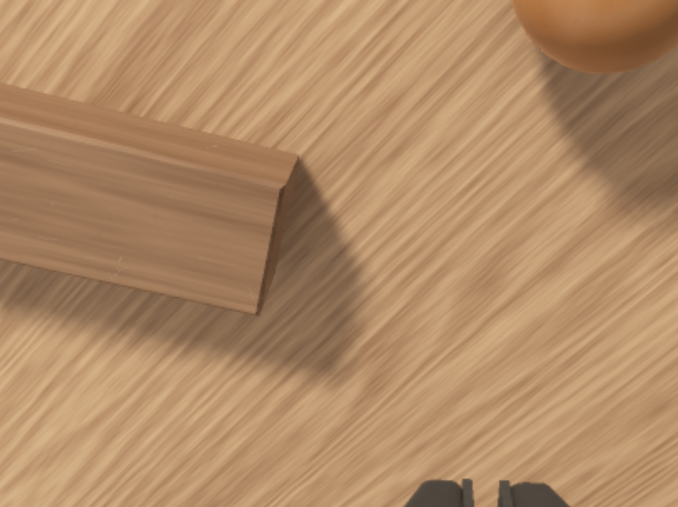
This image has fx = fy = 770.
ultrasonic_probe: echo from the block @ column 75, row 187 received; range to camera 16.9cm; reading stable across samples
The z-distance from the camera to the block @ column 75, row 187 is 16.9cm.
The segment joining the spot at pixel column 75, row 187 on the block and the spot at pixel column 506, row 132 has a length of 9.8cm.
